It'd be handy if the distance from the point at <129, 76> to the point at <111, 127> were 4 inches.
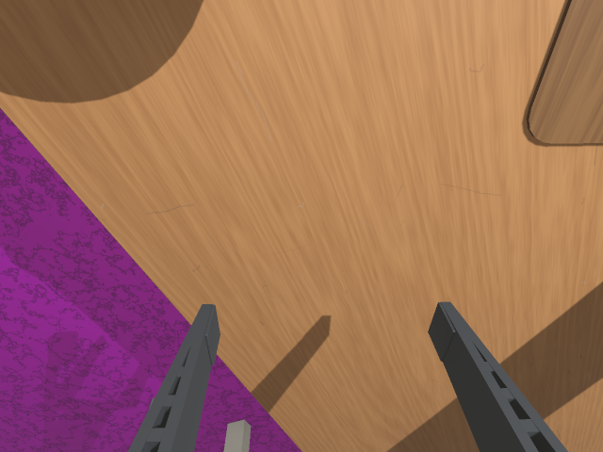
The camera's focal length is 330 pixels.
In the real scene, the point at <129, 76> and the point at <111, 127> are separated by 1 inch, point to point.
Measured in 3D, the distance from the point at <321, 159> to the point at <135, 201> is 4 inches.
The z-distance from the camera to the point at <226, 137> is 5 inches.
